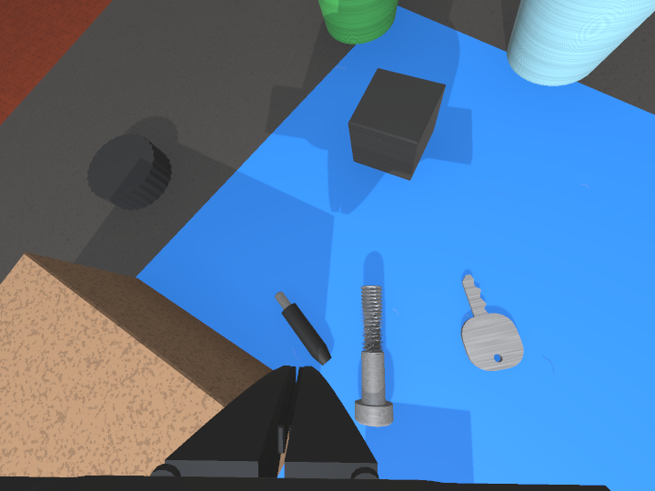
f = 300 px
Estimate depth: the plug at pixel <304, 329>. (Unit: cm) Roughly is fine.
16
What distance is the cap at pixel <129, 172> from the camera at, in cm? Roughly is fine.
20
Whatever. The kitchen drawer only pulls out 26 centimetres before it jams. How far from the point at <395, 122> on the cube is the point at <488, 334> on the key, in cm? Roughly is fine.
12
